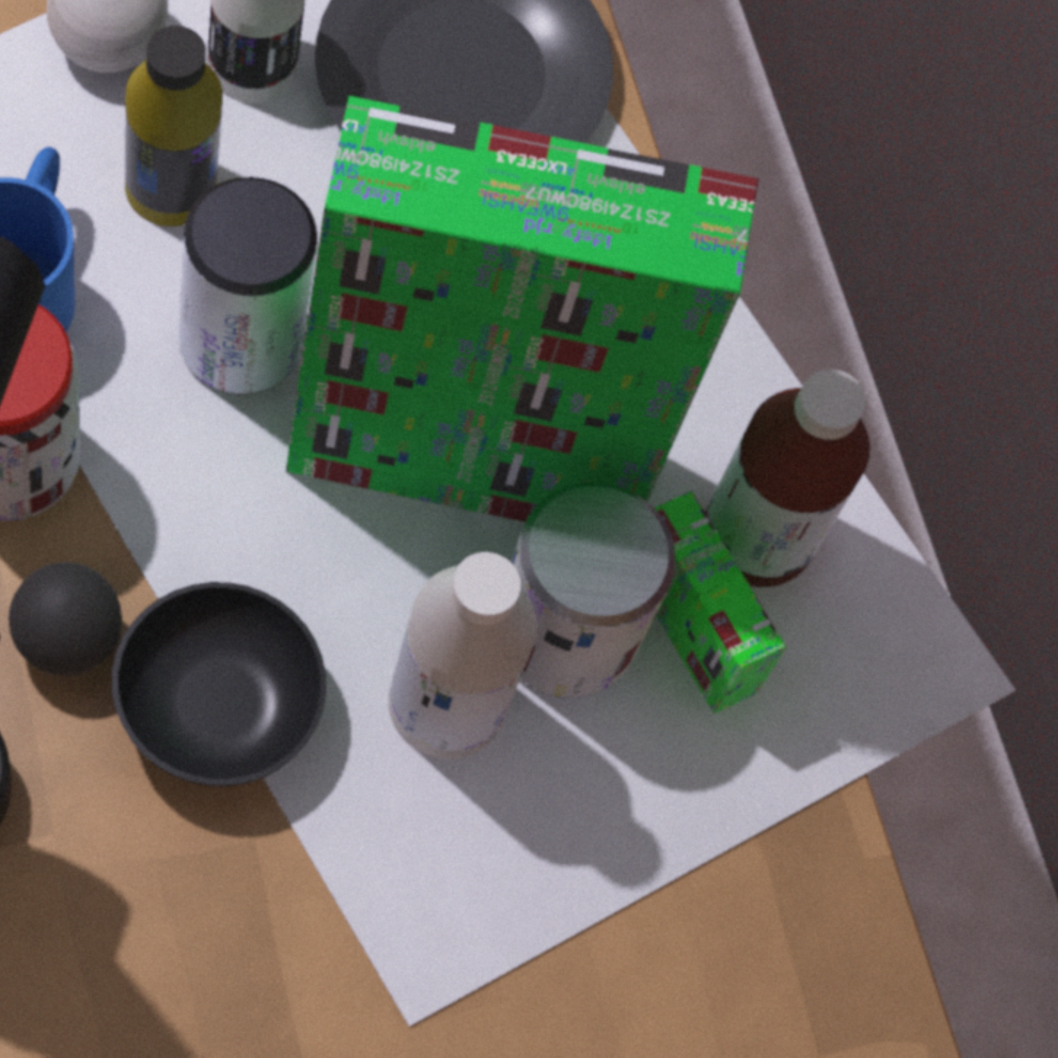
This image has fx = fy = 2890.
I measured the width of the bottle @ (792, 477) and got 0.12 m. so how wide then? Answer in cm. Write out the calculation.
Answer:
Real size ≈ 12.0 cm (your figure)
There's nothing to calculate: the width is 12.0 cm.
